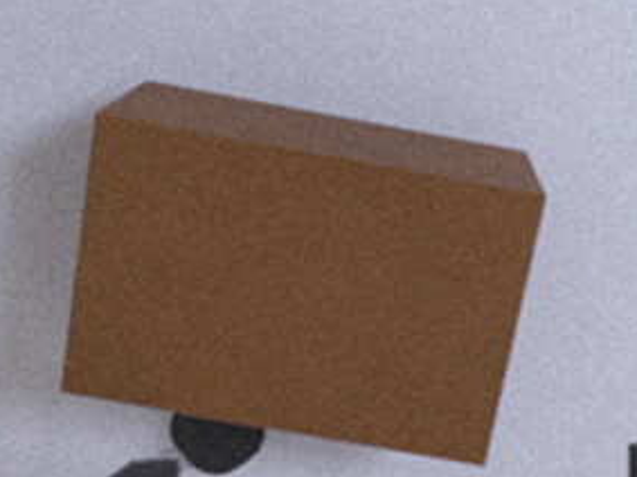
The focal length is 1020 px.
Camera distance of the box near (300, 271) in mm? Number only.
227

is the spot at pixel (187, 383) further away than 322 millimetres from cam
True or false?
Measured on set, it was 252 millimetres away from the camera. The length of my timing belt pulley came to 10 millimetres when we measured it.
False.

